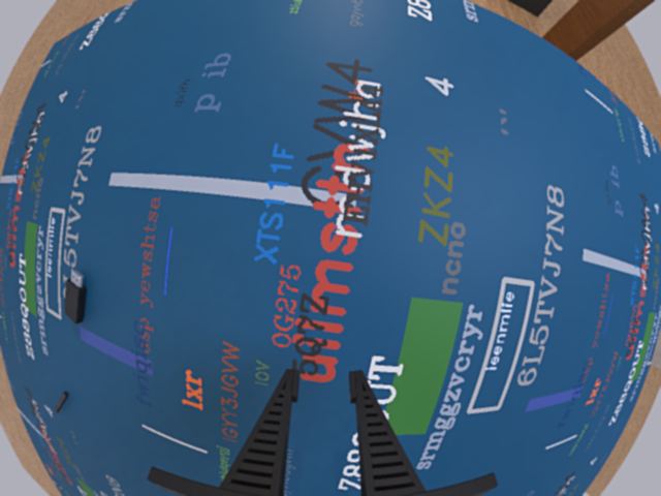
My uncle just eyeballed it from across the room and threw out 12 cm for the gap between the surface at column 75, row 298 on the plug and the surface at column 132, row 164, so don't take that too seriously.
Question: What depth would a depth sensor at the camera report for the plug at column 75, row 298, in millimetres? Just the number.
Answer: 137

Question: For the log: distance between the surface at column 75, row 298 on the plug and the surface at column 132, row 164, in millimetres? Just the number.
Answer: 119

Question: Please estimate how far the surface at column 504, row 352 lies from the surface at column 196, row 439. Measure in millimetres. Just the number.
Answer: 245

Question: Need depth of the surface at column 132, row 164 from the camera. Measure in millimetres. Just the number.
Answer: 150

